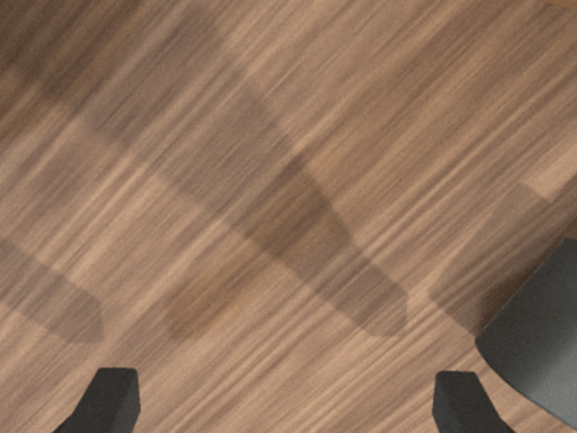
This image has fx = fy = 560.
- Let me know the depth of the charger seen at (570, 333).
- Around 10 cm
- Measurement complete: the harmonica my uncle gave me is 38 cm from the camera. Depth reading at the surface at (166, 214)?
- Around 11 cm
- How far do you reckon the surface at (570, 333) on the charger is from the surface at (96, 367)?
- Around 9.4 cm
